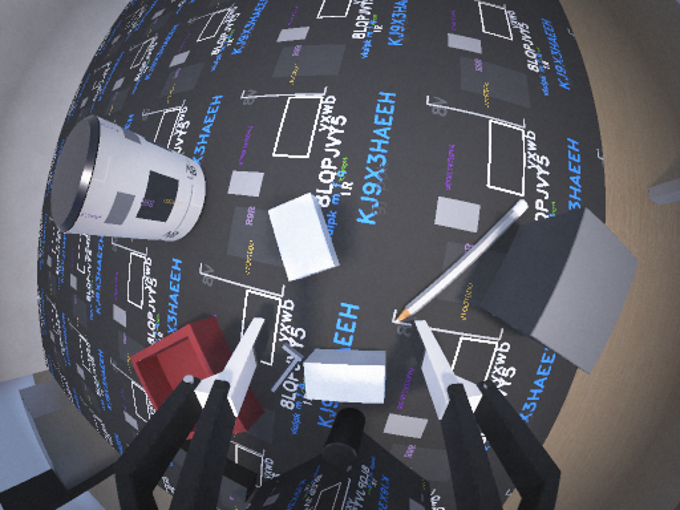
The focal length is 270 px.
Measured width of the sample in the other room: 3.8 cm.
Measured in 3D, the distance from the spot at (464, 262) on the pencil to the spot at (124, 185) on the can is 20.7 cm.
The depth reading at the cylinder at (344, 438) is 13 cm.
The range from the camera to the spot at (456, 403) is 8.3 cm.
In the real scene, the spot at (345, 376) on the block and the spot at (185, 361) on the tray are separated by 15.1 cm, point to point.
